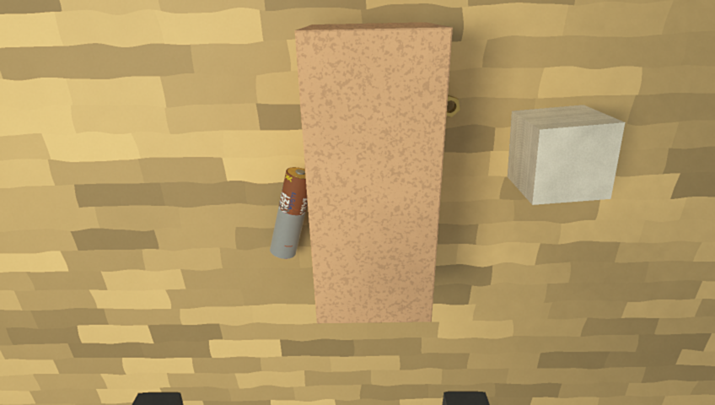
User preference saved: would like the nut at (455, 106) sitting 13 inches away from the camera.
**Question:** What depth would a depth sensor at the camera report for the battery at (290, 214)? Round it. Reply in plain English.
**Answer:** It's roughly 12 inches from the lens.

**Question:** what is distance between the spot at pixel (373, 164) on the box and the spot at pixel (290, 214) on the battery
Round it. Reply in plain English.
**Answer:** Around 4 inches.

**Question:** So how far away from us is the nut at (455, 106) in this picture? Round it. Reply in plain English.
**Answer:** Depth: 11 inches.

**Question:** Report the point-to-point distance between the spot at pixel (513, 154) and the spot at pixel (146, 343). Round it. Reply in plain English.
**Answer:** Around 14 inches, point to point.

